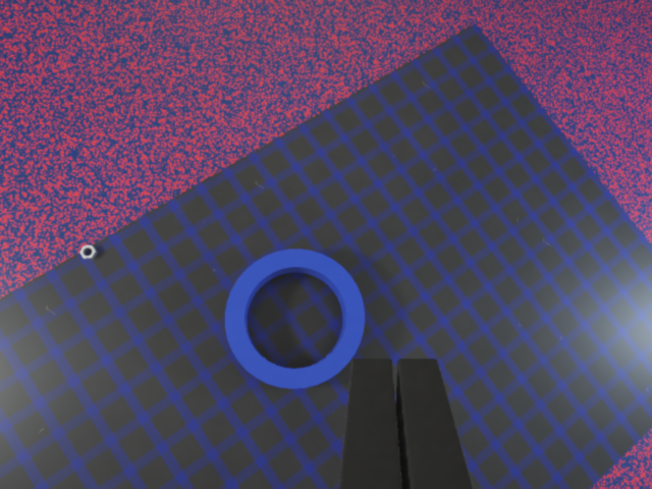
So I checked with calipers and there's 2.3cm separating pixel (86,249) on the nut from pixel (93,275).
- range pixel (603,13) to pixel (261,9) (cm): 38.1
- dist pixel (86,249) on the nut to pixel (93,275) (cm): 2.3
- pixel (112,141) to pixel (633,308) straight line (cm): 51.1
